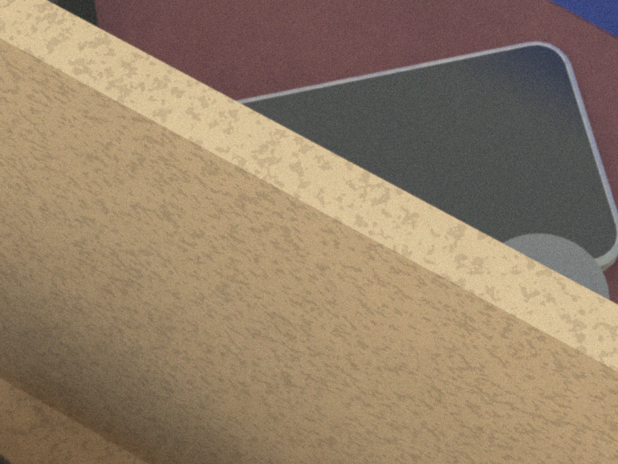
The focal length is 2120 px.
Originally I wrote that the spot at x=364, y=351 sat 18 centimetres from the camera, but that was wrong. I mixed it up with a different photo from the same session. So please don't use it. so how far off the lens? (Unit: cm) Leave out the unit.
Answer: 39.8
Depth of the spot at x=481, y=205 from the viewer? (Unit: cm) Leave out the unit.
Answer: 58.6
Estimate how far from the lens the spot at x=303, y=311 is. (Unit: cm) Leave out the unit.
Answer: 39.8
